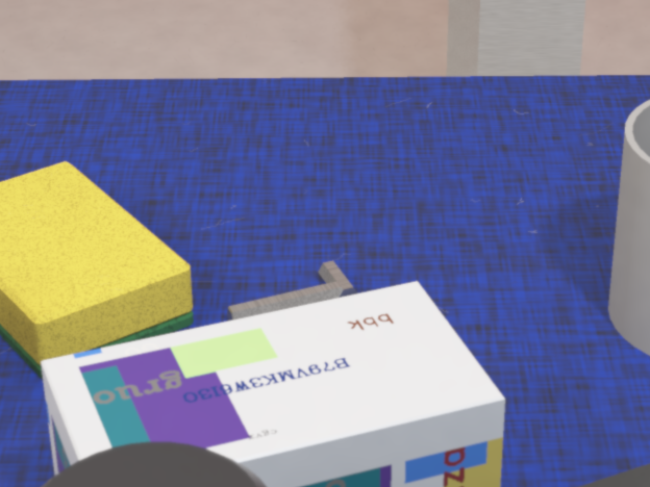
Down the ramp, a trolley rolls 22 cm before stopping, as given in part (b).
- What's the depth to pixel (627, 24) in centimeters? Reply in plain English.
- Its depth is about 273.2 cm.
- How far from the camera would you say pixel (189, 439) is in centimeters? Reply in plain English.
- About 54 cm.
